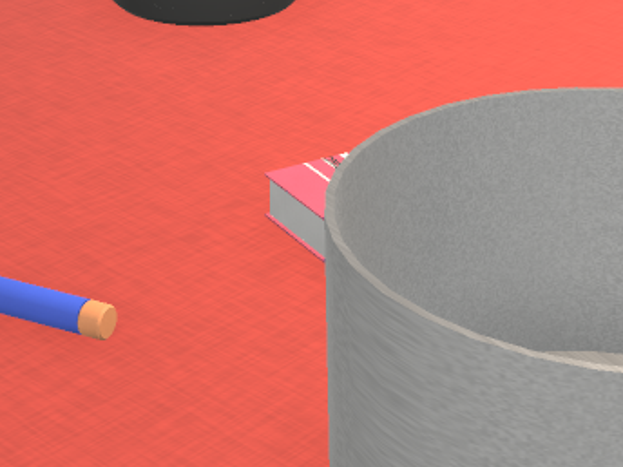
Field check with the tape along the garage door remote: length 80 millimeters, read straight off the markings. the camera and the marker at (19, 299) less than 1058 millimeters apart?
yes
